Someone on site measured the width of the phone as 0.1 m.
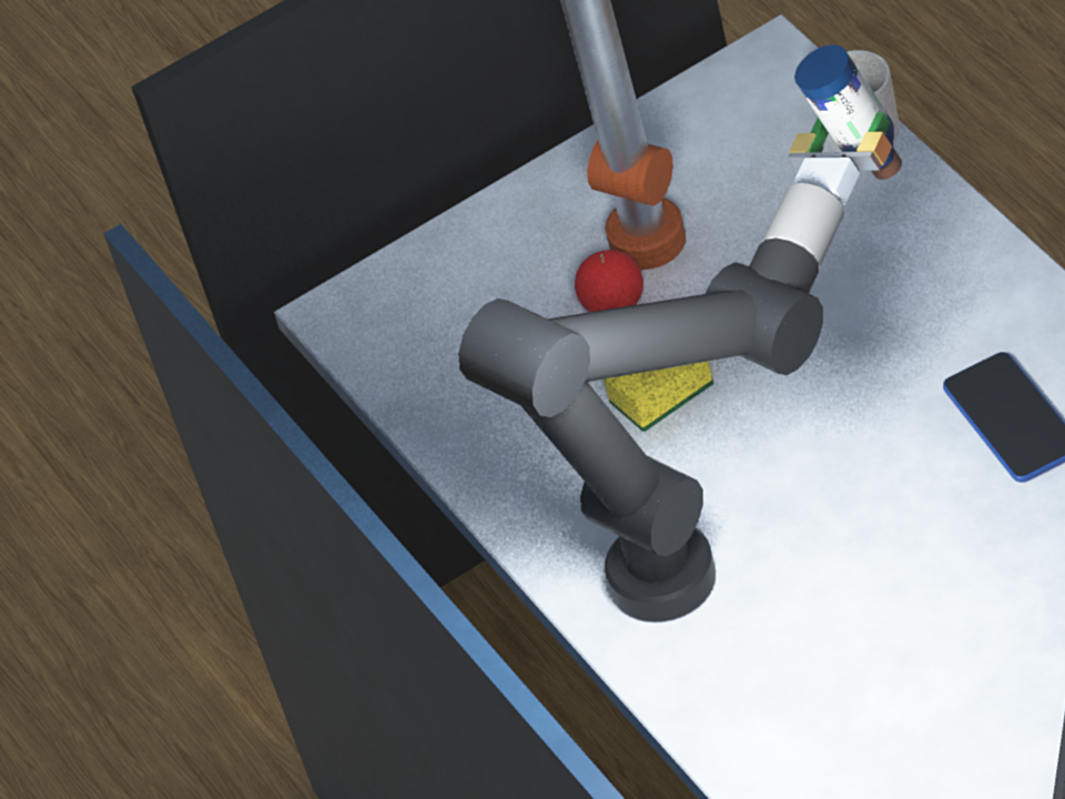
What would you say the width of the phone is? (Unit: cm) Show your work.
True size ~ 10.0 cm (your figure)
No estimate is needed, so the answer is 10.0 cm.
